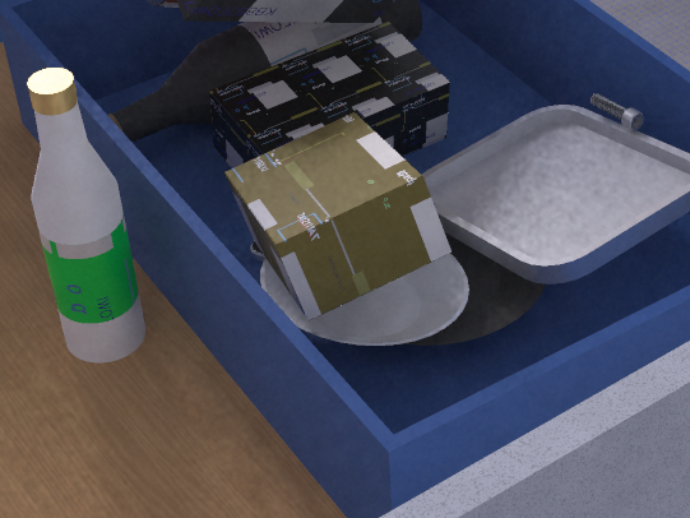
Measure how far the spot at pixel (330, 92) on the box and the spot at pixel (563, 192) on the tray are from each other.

About 219 mm

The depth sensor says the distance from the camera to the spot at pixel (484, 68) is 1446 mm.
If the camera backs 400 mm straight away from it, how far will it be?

1846 mm

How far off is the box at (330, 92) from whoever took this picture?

About 1317 mm

